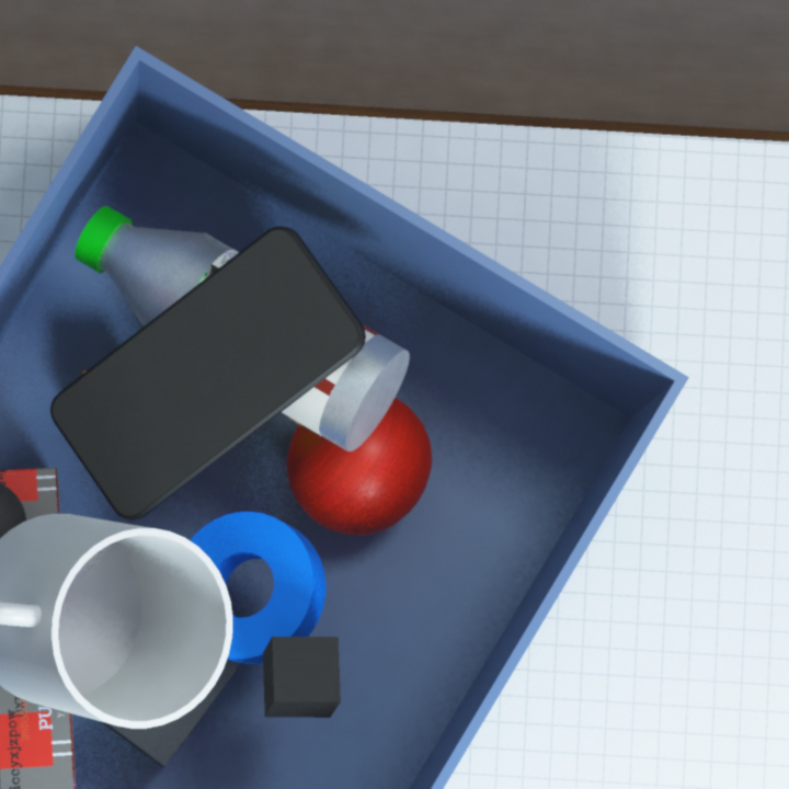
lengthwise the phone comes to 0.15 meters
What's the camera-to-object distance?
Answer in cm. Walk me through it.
True size = 15.0 cm (as stated)
Opposite edges: (84, 466), (329, 279)
Apparent size = √((329 - 84)² + (466 - 279)²) = 308 px
Focal length ≈ 4330 px
Distance = focal length × true size / apparent size = 4330 × 15.0 / 308 = 210.9 cm
